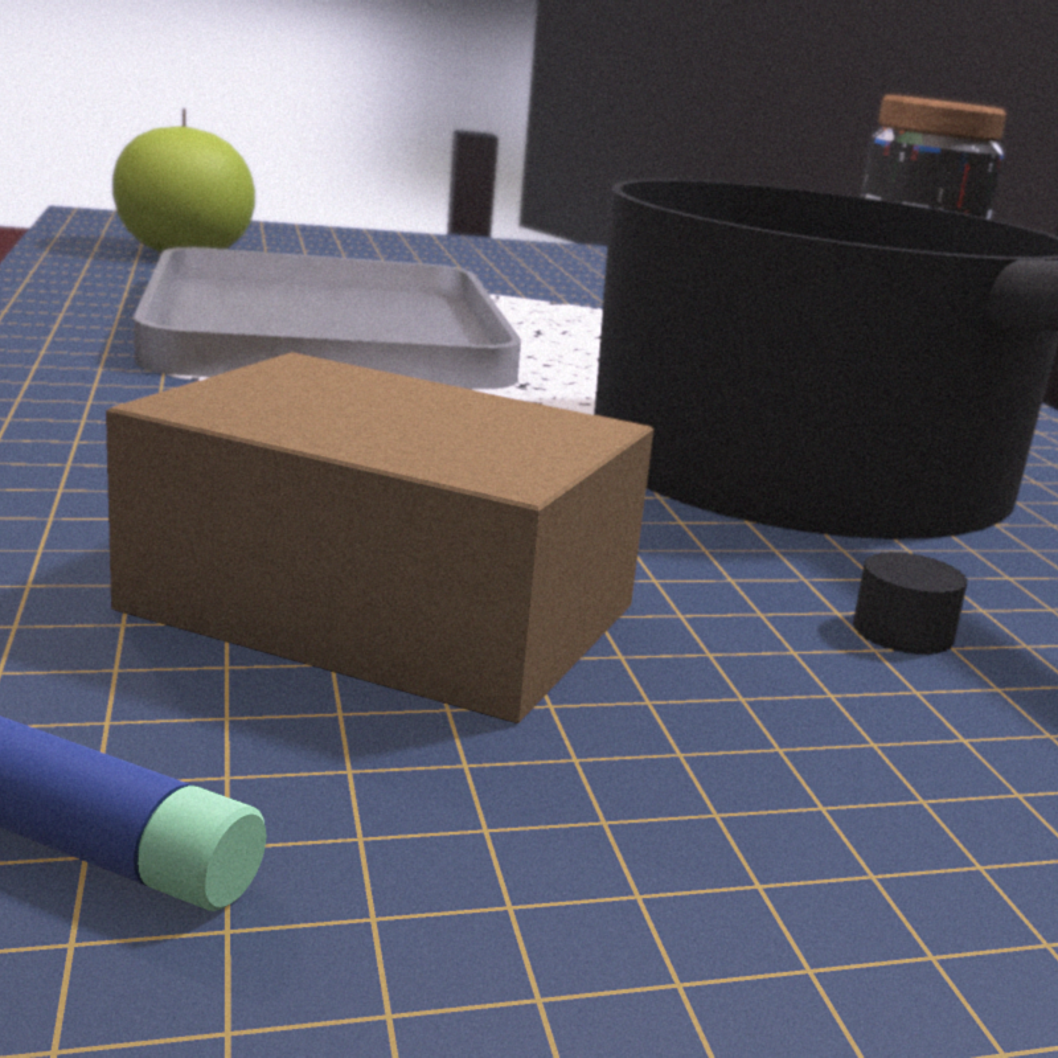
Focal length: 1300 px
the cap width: 3 cm
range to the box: 29 cm
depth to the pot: 41 cm
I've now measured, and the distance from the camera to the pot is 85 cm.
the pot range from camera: 85 cm
